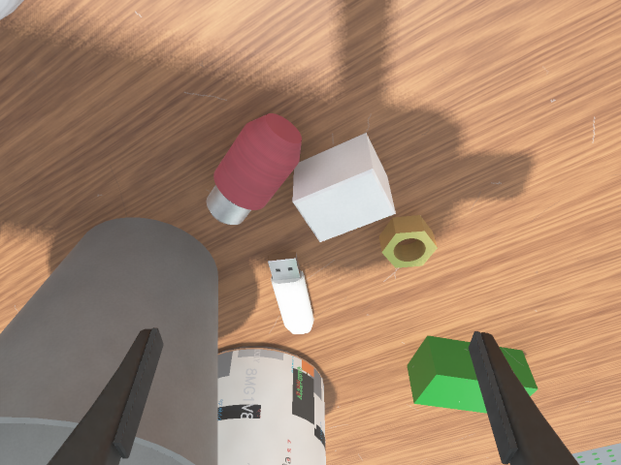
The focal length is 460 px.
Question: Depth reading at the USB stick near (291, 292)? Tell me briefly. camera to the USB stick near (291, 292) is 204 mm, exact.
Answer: 204 mm.

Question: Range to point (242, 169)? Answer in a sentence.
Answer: The depth is 149 mm.

